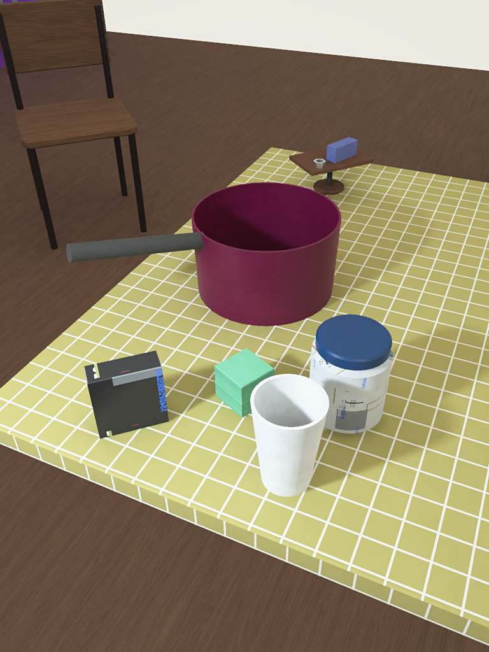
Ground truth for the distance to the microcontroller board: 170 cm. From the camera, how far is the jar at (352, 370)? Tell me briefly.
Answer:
59.8 cm or so.
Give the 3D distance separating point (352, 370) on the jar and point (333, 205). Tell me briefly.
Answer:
My estimate is 31.2 cm.
